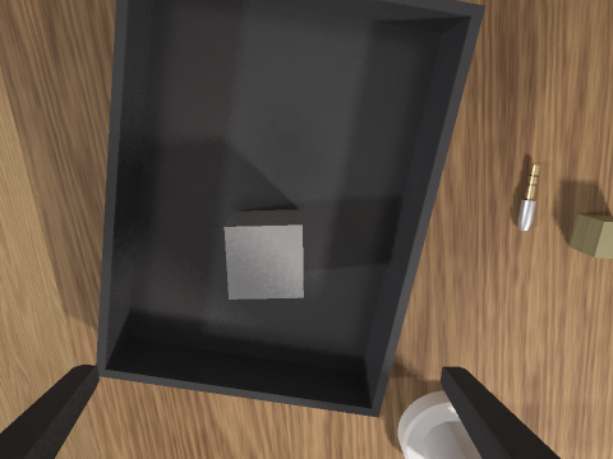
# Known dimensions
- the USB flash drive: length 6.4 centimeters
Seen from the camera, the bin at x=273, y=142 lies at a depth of 33.2 centimeters.
